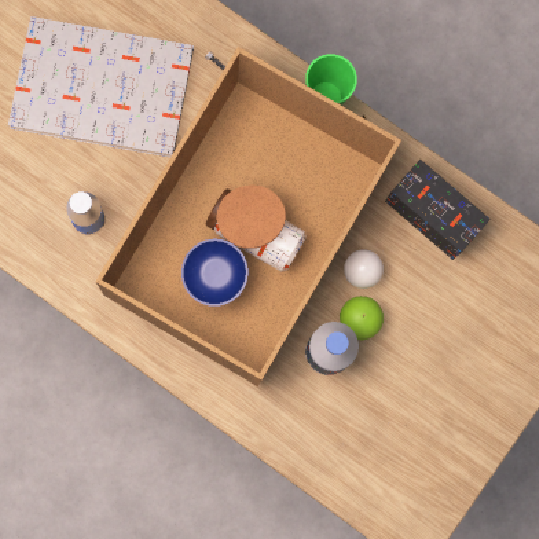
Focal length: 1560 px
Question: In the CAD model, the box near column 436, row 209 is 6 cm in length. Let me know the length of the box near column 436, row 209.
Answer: 6 cm

